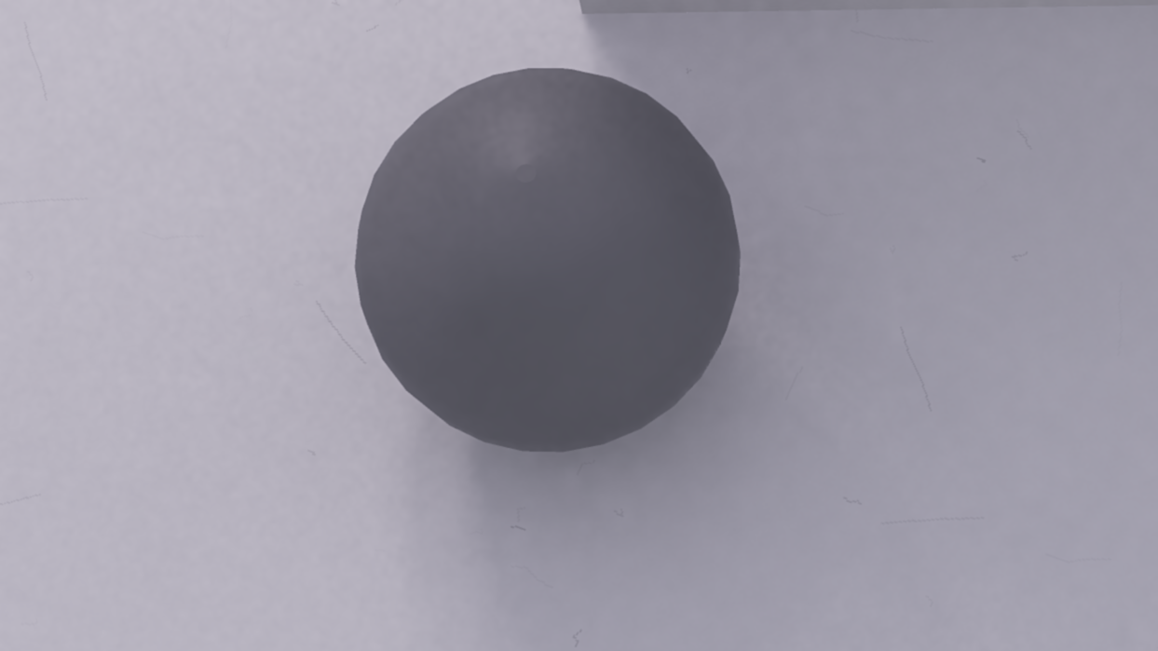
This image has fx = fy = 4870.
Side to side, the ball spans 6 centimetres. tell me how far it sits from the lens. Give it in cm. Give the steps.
Actual span ≈ 6.0 cm, as given
Opposite edges: (358, 295), (735, 223)
Span in the image = √((735 − 358)² + (295 − 223)²) = 384 px
Distance = focal length × actual span / span in the image = 4870 × 6.0 / 384 = 76.1 cm
